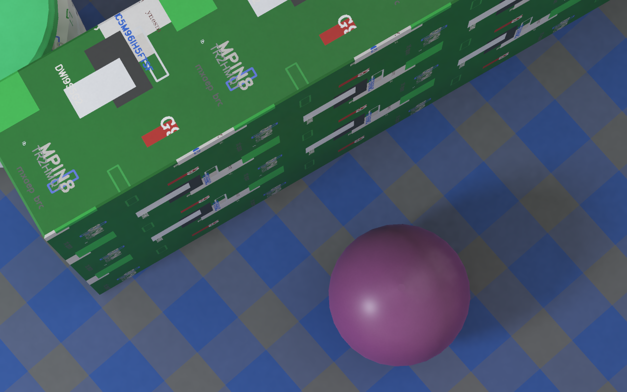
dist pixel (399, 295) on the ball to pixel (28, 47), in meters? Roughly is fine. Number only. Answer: 0.17
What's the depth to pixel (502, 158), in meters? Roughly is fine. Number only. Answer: 0.95
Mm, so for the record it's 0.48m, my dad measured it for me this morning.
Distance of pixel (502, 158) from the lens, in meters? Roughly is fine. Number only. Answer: 0.48
